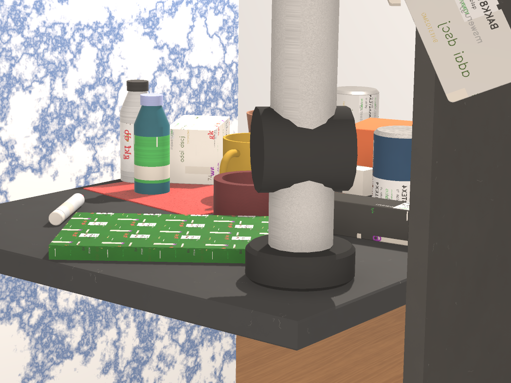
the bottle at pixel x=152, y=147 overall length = 0.13 m
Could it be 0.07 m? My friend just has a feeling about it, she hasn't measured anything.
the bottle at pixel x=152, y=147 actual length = 0.13 m
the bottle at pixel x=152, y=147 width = 0.05 m
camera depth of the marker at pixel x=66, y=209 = 1.54 m
